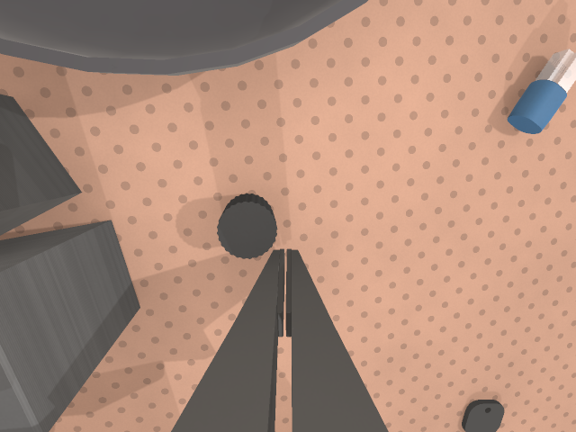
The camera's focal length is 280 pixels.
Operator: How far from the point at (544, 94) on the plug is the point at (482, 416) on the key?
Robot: Just about 7.1 inches.
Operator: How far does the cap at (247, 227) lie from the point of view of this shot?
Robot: Close to 4.2 inches.
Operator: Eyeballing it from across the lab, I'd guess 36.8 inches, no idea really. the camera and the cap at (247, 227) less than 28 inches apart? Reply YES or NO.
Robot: YES
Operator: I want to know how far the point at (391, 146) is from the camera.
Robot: About 5 inches.
